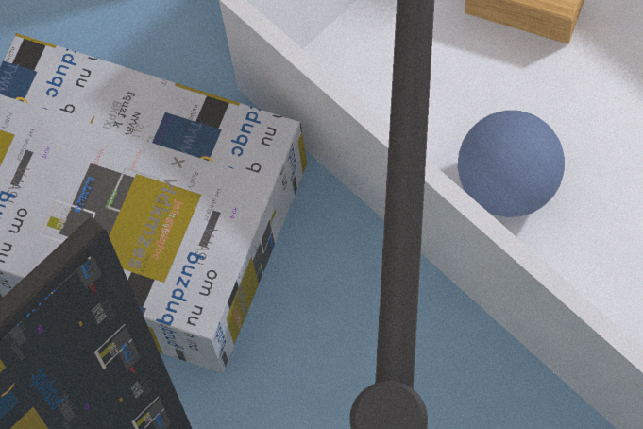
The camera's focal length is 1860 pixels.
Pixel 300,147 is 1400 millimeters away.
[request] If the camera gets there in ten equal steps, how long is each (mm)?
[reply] 140 millimeters
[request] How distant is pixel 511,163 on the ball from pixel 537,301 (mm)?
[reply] 120 millimeters
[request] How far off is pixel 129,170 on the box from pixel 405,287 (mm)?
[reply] 607 millimeters
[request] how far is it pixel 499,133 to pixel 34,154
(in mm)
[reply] 341 millimeters
